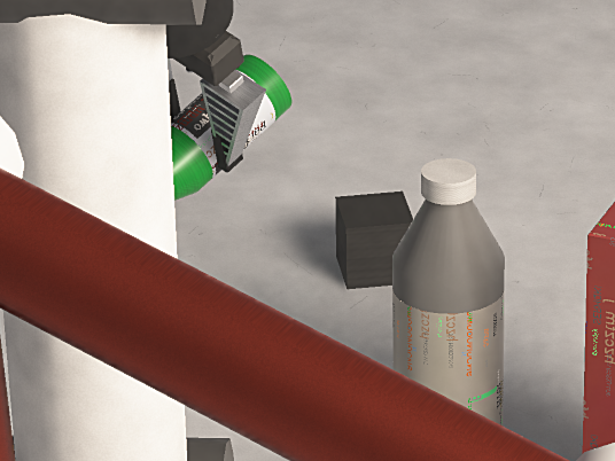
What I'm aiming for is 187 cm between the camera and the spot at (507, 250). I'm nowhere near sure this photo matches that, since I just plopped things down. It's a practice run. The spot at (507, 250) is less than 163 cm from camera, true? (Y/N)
N
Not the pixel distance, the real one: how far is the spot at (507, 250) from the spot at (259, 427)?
~98 cm
